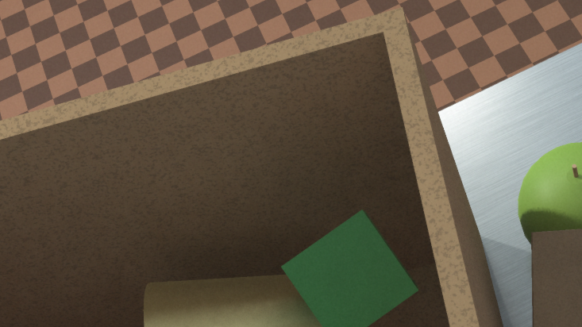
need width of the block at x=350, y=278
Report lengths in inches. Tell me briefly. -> Looks like 1.8 inches.
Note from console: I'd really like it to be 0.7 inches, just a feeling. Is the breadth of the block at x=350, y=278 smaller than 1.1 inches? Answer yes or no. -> No.
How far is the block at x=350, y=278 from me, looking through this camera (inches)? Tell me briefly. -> The camera is 23.4 inches from the block at x=350, y=278.
